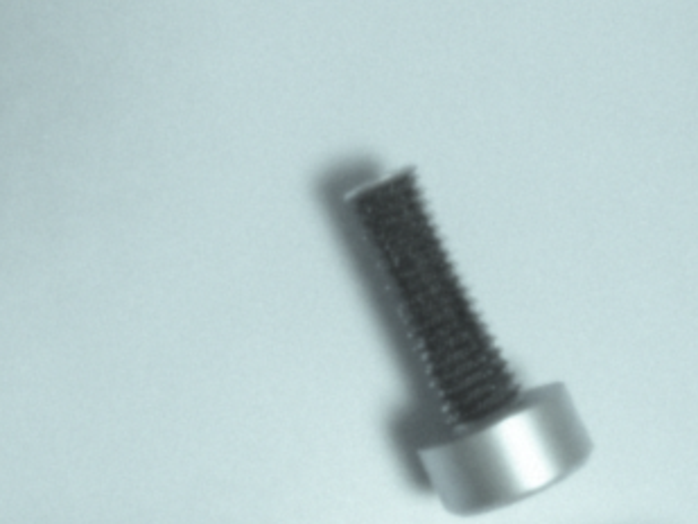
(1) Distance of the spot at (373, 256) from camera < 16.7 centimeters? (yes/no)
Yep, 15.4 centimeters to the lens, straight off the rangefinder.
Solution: Yes.
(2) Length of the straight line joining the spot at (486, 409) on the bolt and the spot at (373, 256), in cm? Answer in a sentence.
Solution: It comes to 2.6 centimeters.
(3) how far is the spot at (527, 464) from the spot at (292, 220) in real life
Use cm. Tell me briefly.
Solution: 4.2 centimeters
